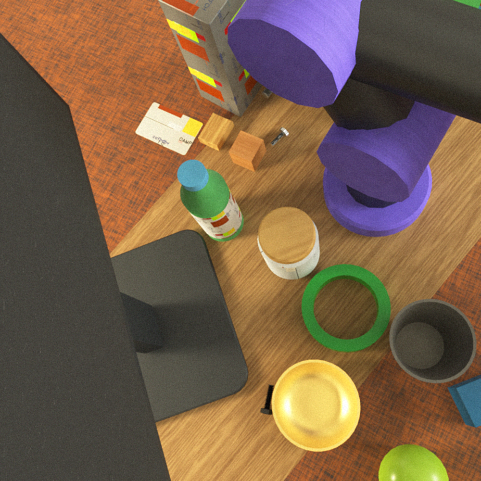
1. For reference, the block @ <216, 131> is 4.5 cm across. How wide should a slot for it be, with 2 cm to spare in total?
6.5 cm.
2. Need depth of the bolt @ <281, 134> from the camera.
89.9 cm.
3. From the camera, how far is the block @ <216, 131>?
91.1 cm.
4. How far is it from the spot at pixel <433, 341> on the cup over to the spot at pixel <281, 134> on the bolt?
41.7 cm.
